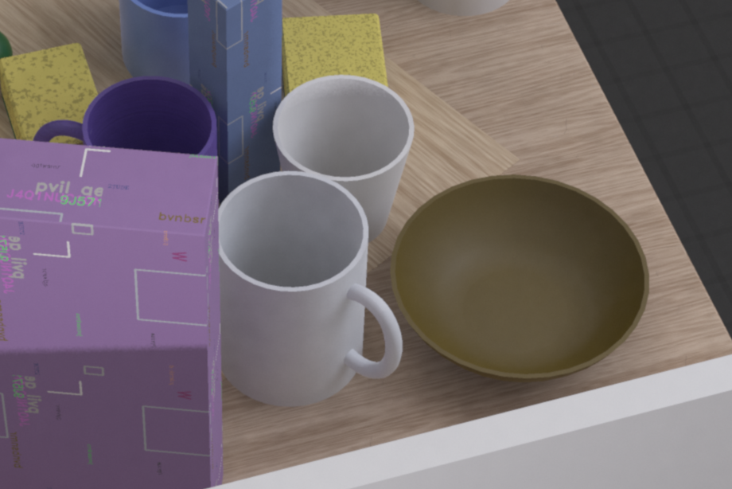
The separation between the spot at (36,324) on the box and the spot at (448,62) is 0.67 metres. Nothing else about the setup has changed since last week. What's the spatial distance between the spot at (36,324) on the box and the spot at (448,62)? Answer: It's 0.67 metres.
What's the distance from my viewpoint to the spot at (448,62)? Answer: The camera is 2.45 metres from the spot at (448,62).
